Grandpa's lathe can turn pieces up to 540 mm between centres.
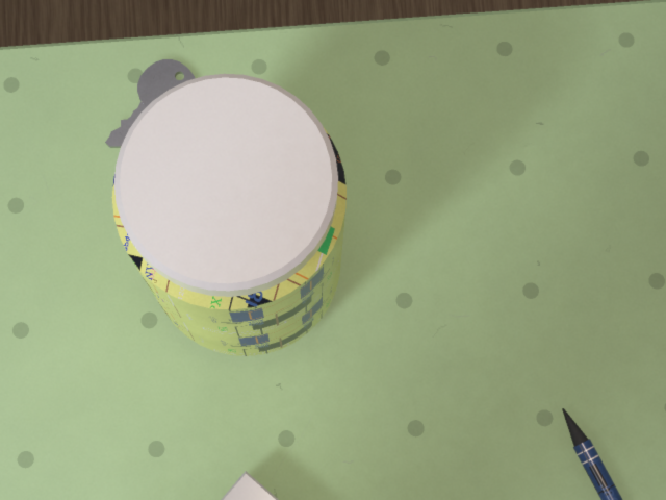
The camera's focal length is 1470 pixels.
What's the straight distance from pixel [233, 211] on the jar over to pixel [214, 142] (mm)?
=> Roughly 24 mm.
